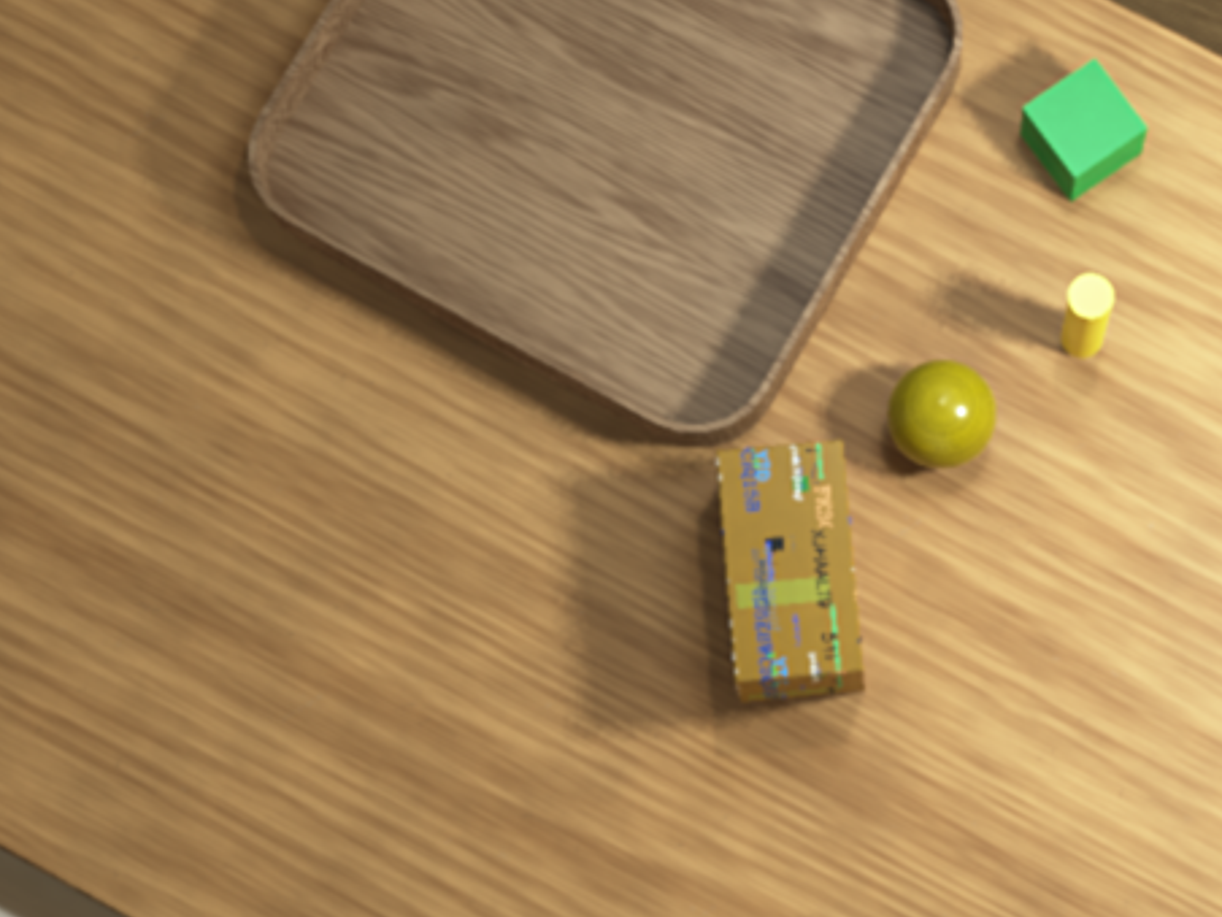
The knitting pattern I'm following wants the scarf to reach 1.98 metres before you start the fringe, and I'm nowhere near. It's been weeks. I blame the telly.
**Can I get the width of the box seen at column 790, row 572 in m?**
0.06 metres

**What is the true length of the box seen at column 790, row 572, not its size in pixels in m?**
0.13 metres

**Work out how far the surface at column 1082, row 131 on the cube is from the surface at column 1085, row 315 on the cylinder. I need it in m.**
0.12 metres

